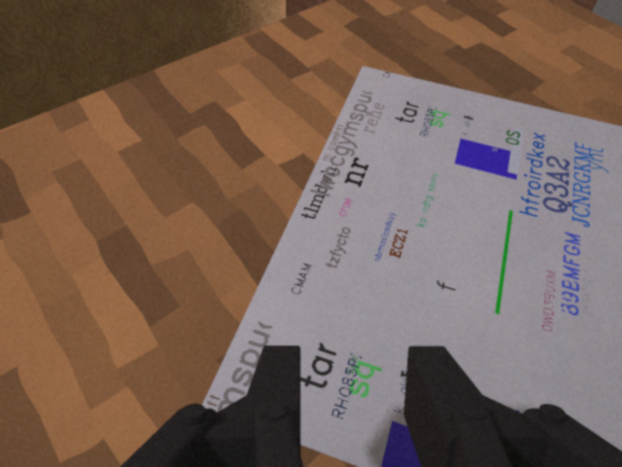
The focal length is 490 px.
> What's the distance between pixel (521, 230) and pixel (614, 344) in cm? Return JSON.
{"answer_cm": 5.9}
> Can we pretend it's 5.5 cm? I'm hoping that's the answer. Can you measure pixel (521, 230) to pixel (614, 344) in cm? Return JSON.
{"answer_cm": 5.9}
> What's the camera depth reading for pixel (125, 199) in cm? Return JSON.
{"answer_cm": 22.5}
